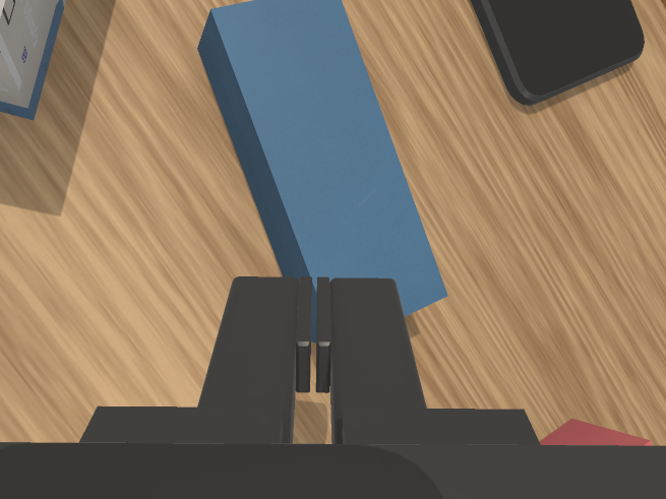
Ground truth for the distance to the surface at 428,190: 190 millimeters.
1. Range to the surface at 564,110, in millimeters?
Depth: 214 millimeters.
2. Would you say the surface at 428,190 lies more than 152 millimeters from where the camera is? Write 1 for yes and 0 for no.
1
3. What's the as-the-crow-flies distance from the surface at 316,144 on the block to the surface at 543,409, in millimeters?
Straight line: 127 millimeters.
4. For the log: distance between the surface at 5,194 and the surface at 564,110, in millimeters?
It comes to 191 millimeters.
